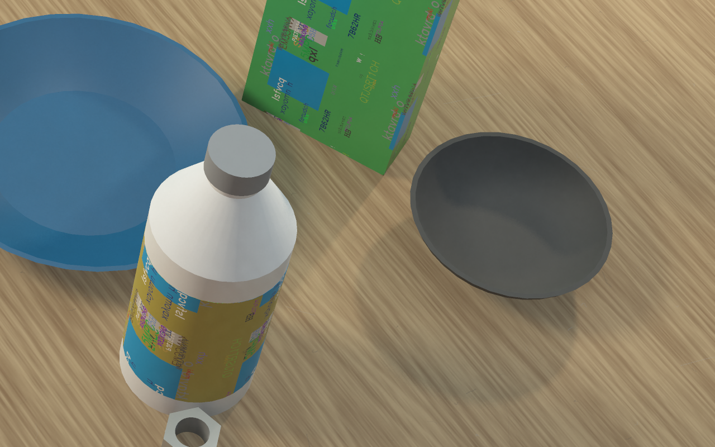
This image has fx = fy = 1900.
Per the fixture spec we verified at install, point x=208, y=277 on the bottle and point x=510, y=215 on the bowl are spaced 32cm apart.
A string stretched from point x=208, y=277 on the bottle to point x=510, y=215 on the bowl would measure 32cm.
